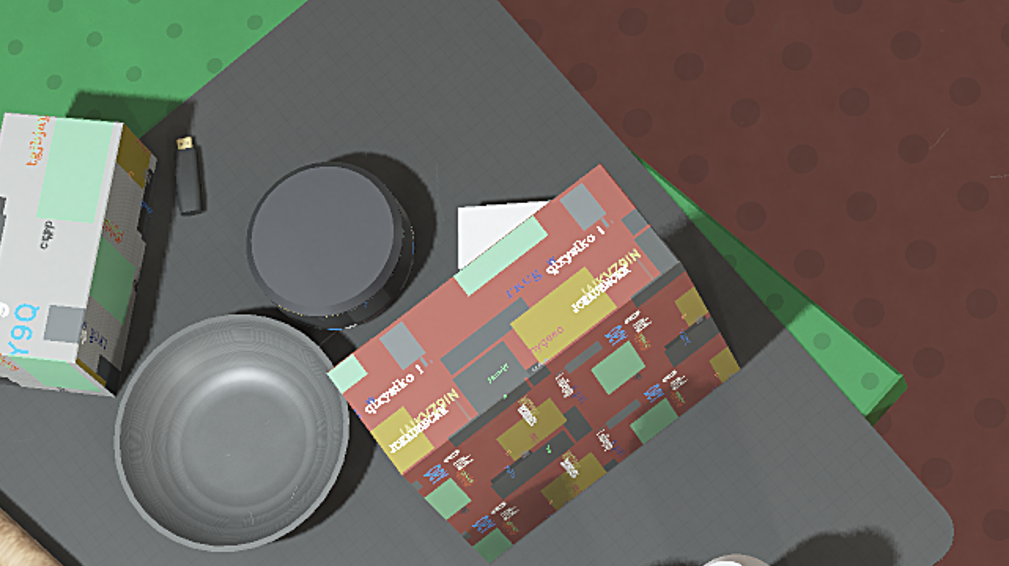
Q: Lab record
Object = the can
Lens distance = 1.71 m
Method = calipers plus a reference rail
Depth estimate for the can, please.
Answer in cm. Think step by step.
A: Depth ≈ 171.0 cm (given)
There's nothing to calculate: the depth is 171.0 cm.
